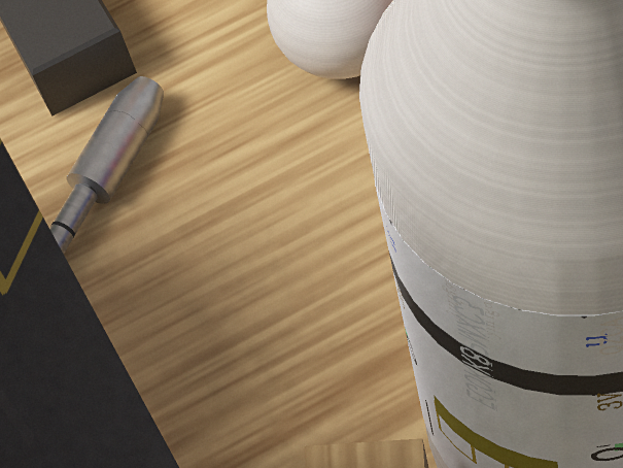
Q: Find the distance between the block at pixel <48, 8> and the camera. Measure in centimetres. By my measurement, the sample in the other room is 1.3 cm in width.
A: 39.7 cm.
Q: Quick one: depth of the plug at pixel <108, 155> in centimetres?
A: 38 cm.
